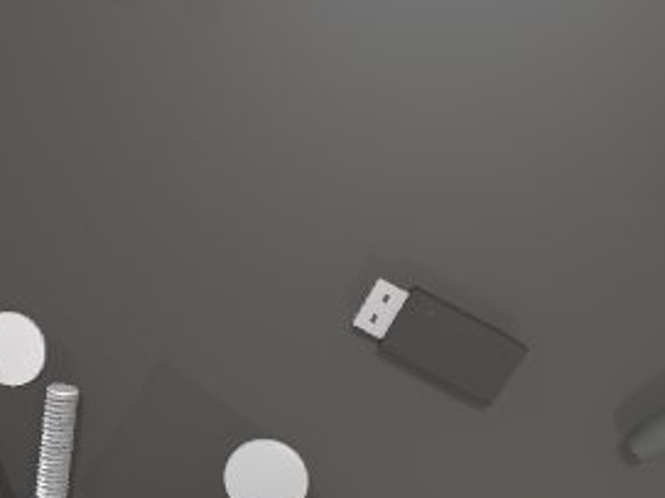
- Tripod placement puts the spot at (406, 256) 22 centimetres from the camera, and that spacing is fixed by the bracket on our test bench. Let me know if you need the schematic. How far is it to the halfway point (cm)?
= 11
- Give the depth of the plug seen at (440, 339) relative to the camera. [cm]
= 21.2
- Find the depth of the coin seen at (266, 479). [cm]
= 22.3
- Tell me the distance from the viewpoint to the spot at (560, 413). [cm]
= 22
